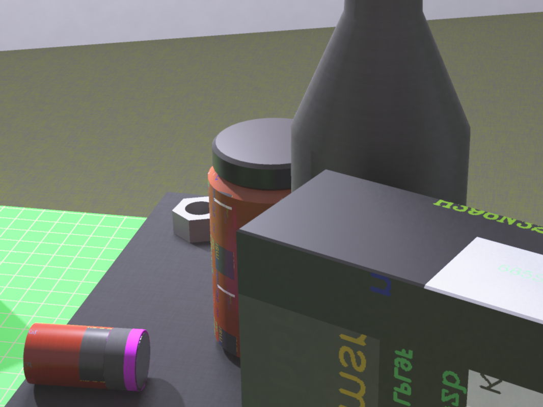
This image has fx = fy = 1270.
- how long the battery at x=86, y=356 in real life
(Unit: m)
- 0.067 m
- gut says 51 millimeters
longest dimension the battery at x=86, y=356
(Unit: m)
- 0.067 m
